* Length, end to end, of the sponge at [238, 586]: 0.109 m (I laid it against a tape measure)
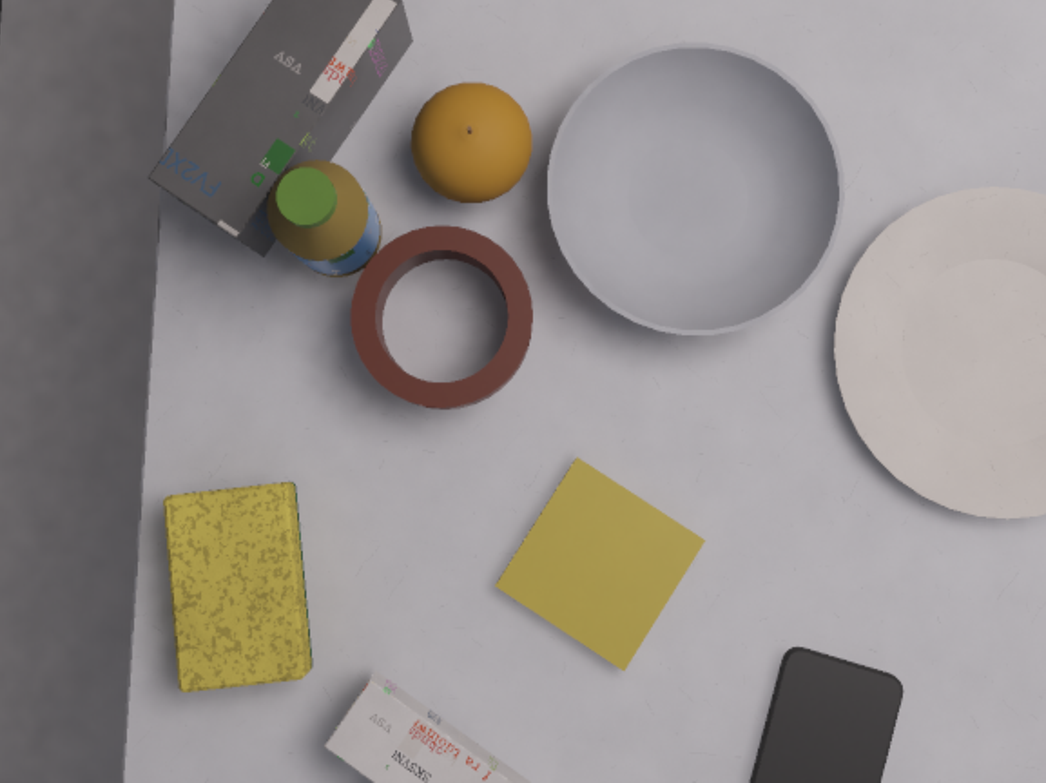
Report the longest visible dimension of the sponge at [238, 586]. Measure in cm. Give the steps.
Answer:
Actual size = 10.9 cm (your figure)
Answer: 10.9 cm
